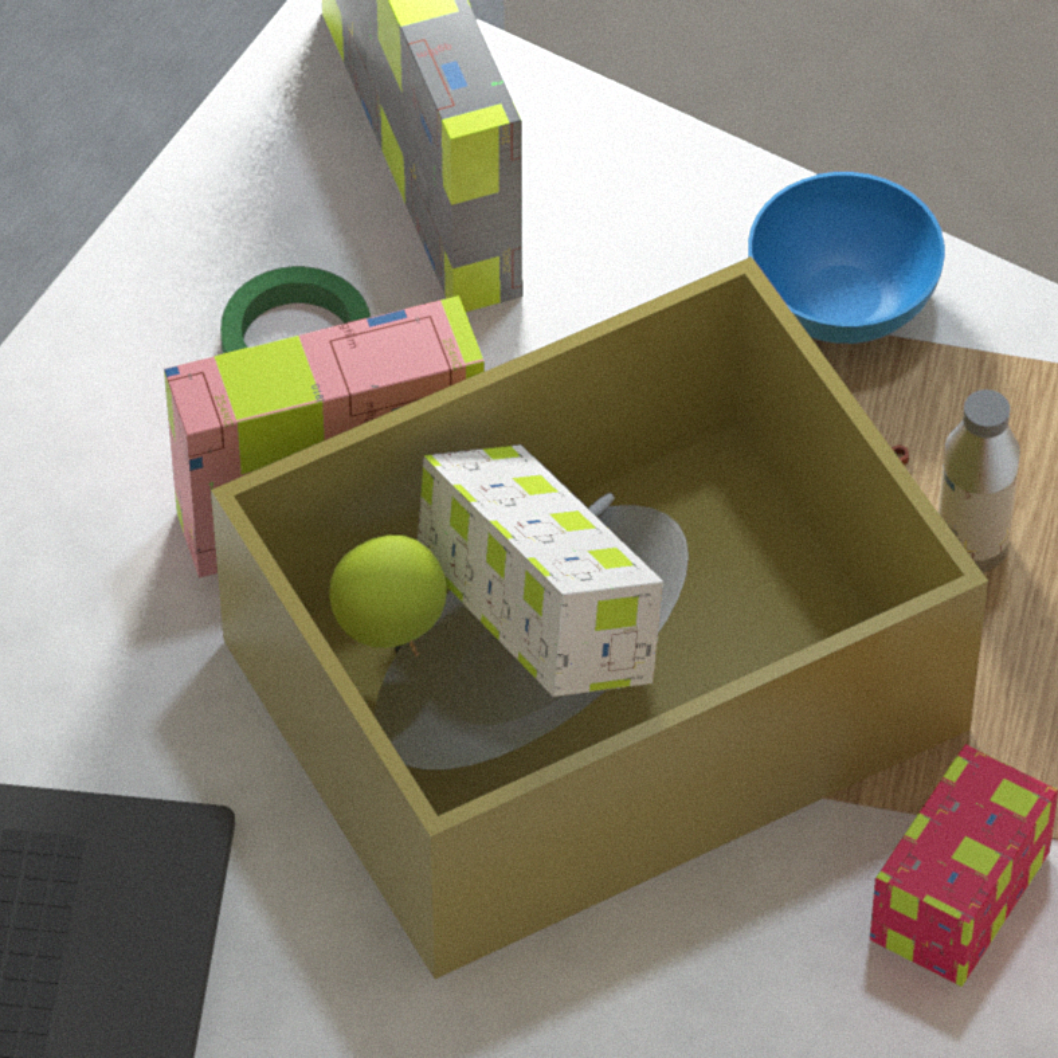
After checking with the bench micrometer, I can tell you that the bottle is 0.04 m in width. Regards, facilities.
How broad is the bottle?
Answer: 0.04 m
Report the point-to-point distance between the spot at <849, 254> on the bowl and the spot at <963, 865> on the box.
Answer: 0.45 m
